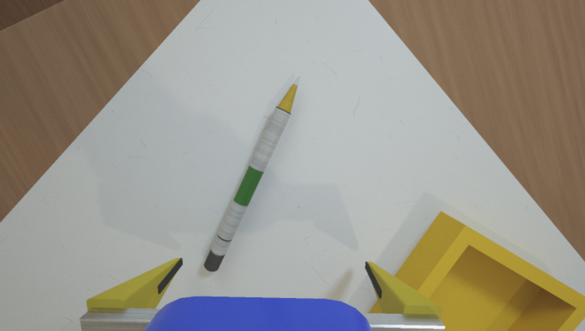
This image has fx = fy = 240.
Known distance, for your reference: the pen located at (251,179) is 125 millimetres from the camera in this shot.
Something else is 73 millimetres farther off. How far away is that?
198 millimetres

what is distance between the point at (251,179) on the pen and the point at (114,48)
roughly 96 millimetres

